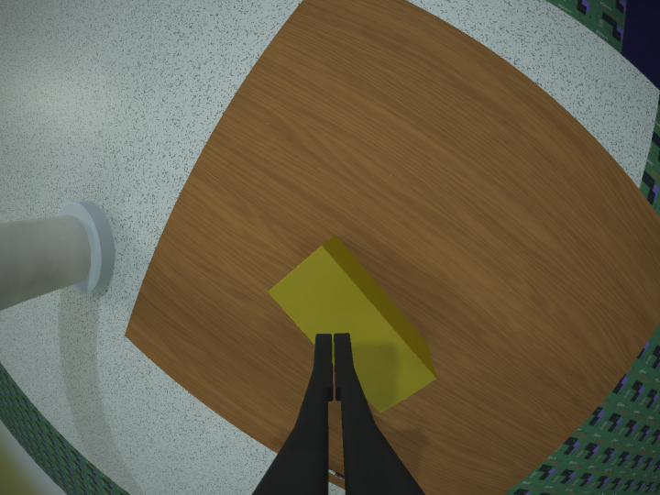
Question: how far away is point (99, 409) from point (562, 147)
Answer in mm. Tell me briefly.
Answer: 545 mm

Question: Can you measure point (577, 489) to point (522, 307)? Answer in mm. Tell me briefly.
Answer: About 2098 mm apart.

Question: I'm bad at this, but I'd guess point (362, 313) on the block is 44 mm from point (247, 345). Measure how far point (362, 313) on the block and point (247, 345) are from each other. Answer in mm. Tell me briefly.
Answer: About 115 mm apart.

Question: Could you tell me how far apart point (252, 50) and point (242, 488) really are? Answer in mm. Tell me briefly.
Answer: Around 415 mm.

